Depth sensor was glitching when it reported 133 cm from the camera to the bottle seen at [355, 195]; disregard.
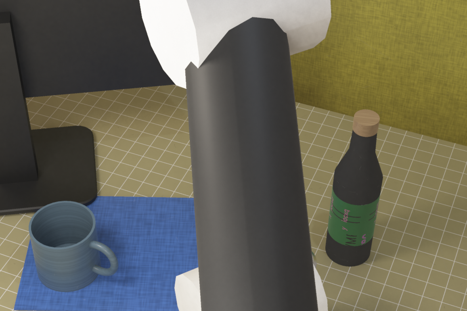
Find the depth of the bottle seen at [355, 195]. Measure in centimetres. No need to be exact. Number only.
114
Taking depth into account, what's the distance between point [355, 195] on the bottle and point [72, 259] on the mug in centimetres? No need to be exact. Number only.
36
